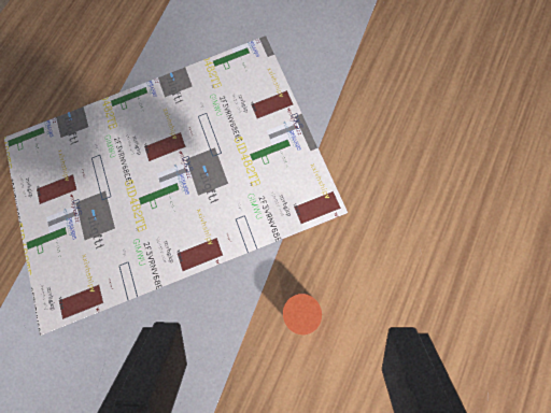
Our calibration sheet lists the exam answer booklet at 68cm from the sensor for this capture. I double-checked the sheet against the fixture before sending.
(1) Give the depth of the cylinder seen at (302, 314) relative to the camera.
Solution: 25cm
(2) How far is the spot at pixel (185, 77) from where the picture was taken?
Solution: 35.2cm
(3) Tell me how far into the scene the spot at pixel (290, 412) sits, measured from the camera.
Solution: 26.7cm
